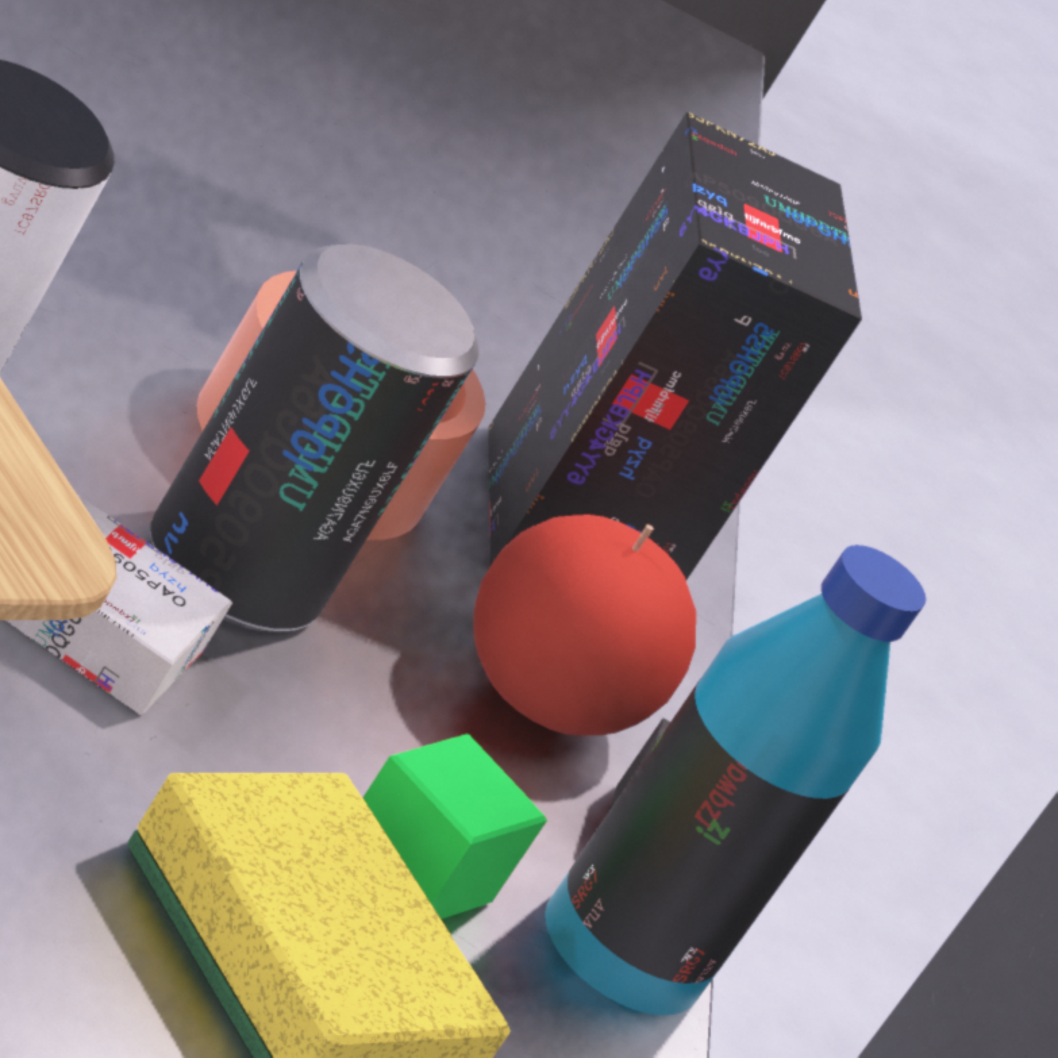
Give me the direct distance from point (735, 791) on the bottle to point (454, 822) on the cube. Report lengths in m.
0.09 metres

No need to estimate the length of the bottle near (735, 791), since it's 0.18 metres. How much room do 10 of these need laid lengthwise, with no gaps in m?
1.8 metres

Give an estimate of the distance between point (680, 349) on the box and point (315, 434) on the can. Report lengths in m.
0.17 metres

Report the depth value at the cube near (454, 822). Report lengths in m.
1.41 metres

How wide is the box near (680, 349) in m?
0.16 metres

